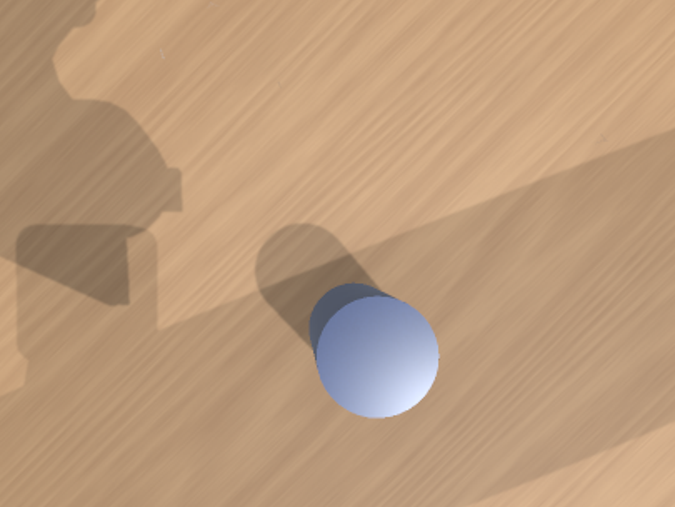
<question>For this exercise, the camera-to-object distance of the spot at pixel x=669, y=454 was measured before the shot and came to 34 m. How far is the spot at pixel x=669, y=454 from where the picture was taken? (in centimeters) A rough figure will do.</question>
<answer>34 m can't be right. It looks like about 34 cm.</answer>
